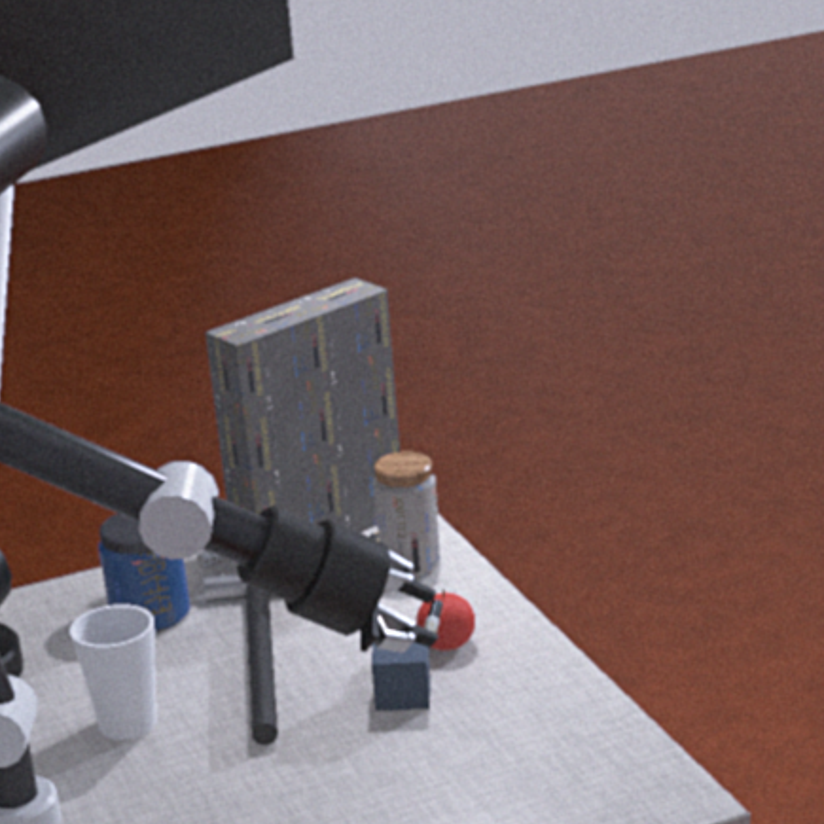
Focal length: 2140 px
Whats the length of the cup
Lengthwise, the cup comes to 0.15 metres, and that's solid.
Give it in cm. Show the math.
True span: about 15.0 cm (your figure)
There's nothing to calculate: the length is 15.0 cm.
